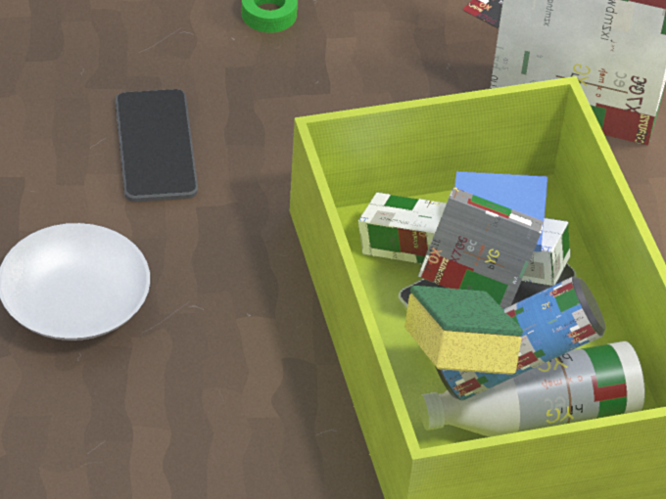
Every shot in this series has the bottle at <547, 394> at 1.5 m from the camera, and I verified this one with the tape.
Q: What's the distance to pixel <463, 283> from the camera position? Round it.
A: 1.5 m
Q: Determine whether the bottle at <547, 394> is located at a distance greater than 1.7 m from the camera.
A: No
